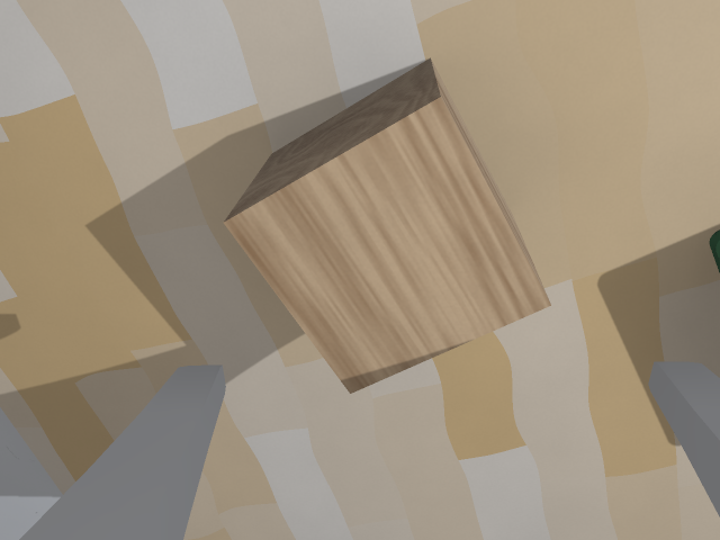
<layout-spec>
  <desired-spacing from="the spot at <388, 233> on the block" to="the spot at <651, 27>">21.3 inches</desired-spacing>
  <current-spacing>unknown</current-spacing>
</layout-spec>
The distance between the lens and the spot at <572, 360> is 7.4 inches.
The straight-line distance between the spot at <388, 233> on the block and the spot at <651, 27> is 3.4 inches.
